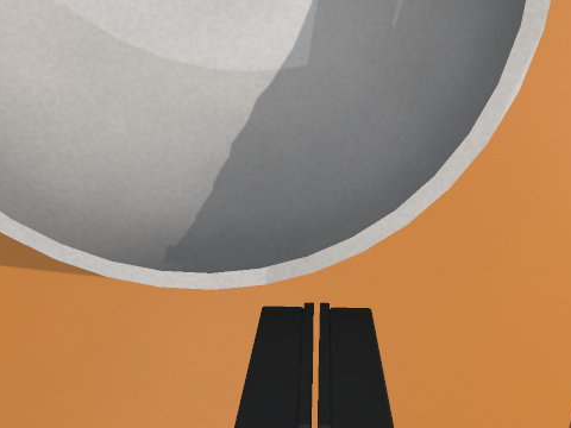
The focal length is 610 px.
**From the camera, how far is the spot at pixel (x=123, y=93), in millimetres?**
104 mm, roughly.

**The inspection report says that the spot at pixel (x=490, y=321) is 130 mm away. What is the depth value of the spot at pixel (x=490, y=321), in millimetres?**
The depth is 130 mm.

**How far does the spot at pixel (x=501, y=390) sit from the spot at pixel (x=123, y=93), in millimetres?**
Straight line: 105 mm.

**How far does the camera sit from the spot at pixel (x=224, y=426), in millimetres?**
The depth is 148 mm.

